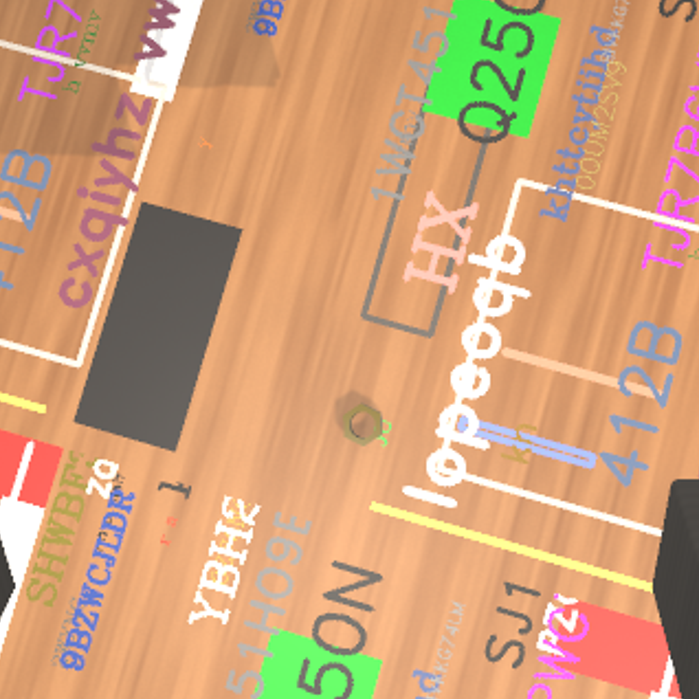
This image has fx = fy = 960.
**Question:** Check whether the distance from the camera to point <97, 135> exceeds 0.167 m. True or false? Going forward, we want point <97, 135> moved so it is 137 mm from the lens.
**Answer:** true

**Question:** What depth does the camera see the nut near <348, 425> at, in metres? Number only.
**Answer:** 0.25

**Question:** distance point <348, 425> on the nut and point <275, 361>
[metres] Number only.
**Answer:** 0.027

